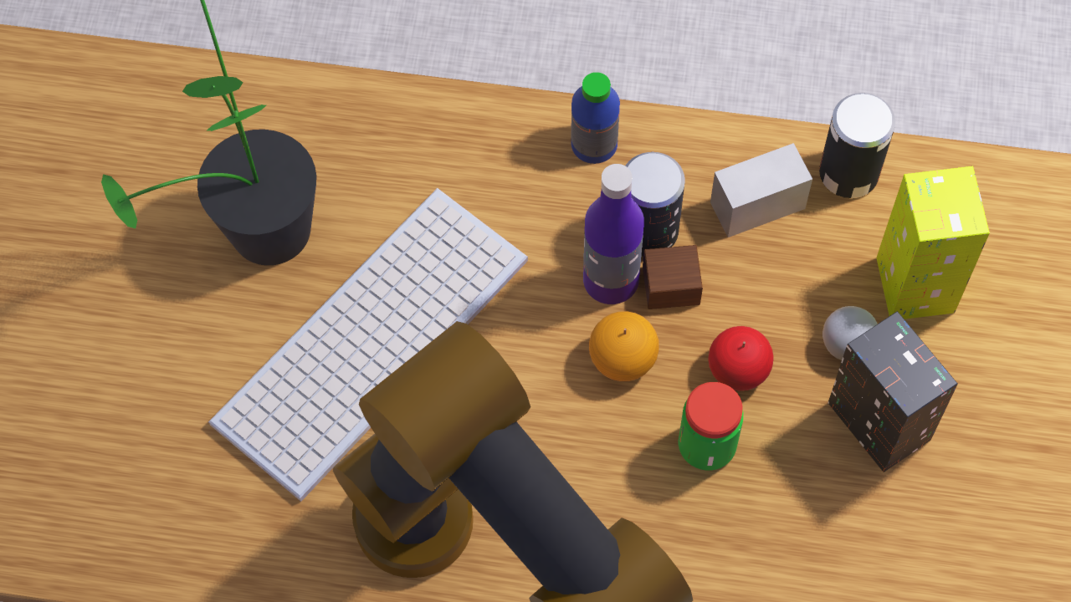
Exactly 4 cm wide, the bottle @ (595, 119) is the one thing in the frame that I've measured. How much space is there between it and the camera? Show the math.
True size = 4.0 cm, as given
Edge pixels: (571, 117), (618, 117)
Apparent size = 618 - 571 = 47 px
Focal length ≈ 2000 px
Distance from the camera = focal length · true size / apparent size = 2000 · 4.0 / 47 = 170.2 cm
